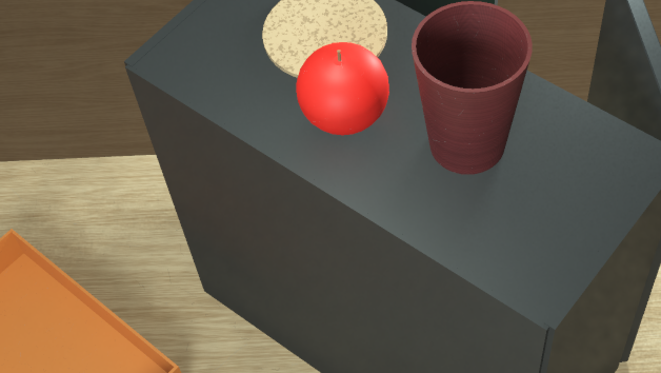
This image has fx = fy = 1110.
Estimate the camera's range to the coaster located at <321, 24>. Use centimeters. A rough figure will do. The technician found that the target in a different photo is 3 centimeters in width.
92
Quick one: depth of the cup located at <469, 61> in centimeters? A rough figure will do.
82
